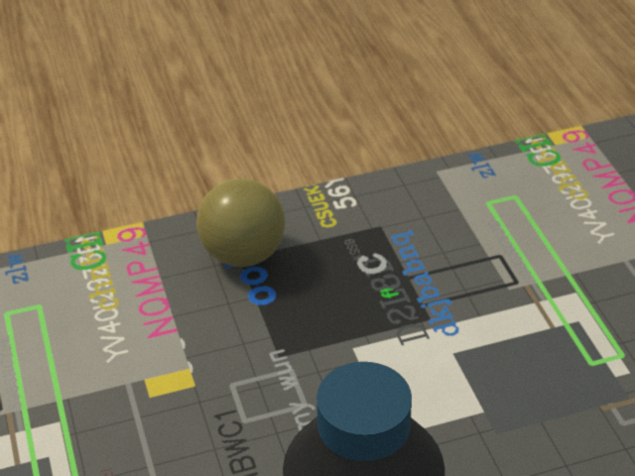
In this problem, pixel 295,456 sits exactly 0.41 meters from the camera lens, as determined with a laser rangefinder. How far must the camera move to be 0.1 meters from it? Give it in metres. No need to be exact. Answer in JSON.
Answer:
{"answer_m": 0.31}
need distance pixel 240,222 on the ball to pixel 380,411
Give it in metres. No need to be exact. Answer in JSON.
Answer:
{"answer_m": 0.21}
